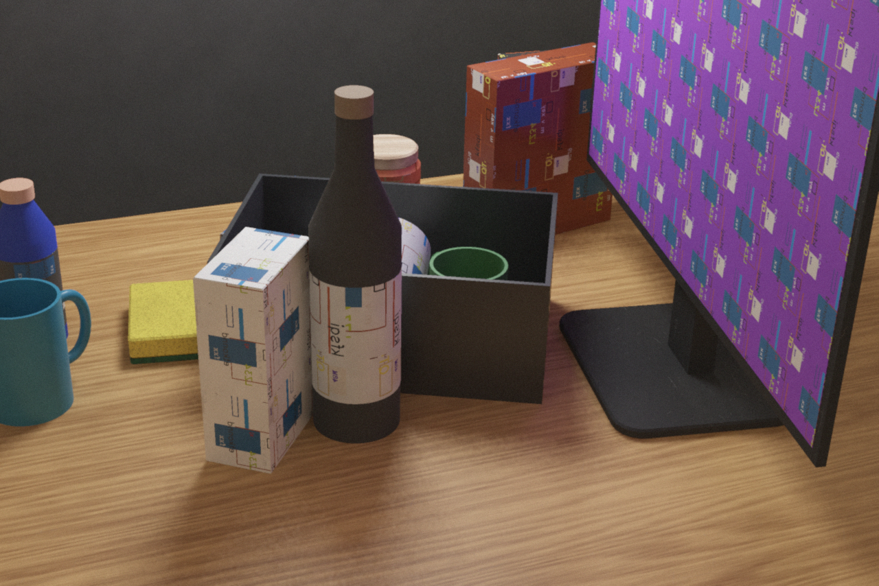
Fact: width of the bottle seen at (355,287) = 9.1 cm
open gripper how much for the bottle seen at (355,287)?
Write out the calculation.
True size = 9.1 cm (as stated)
So the width is 9.1 cm.
